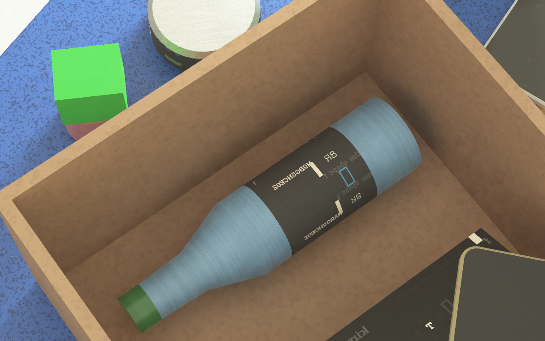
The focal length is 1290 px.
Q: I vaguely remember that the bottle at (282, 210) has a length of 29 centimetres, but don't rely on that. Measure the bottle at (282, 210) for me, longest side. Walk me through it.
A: Depth ≈ 88.3 cm
Endpoints: (127, 316), (406, 125)
Apparent size = √((406 - 127)² + (316 - 125)²) = 338 px
Actual size = depth × apparent size / focal length = 88.3 × 338 / 1290 = 23.1 cm
